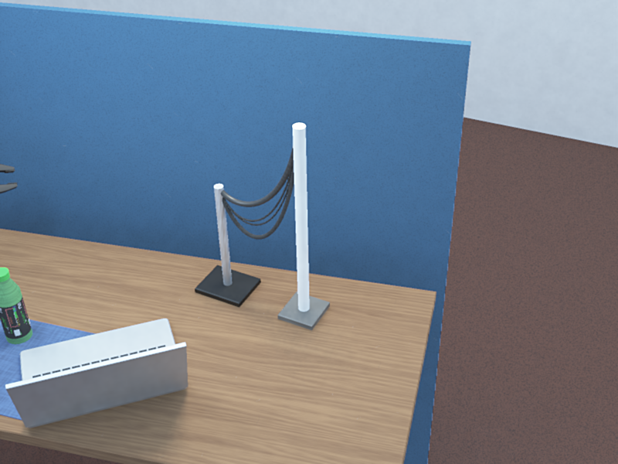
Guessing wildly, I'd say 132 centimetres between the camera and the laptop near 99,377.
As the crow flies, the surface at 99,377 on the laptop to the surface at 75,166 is 81 centimetres.
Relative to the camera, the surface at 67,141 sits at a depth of 208 centimetres.
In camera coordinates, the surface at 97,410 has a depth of 158 centimetres.
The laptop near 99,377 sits 146 centimetres from the camera.
